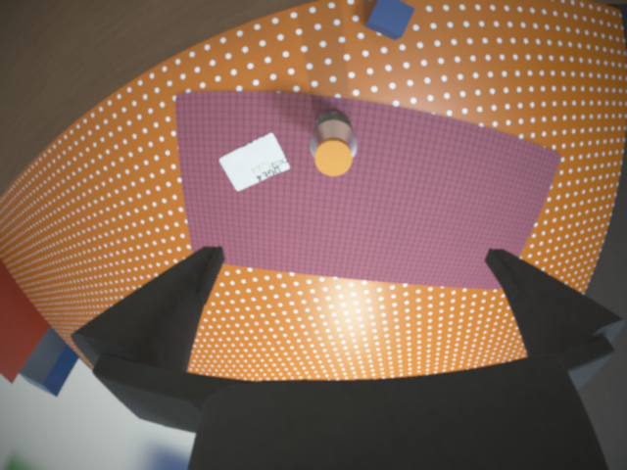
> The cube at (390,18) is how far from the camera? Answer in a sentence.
The range from the camera to the cube at (390,18) is 9 inches.
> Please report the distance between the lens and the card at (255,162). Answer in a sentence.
The distance from the camera to the card at (255,162) is 14.5 inches.
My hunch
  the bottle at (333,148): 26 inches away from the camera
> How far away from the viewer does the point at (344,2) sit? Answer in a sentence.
The camera sees the point at (344,2) at a depth of 9.9 inches.
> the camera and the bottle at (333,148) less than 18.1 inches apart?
Yes.
